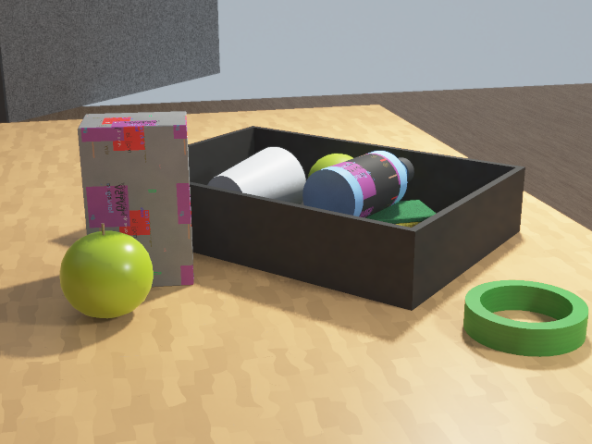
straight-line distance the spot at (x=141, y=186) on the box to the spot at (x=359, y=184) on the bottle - 211mm
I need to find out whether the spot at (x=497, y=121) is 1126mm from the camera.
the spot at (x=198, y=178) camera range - 1060mm
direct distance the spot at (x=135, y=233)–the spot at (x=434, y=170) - 378mm
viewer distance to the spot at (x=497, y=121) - 4695mm
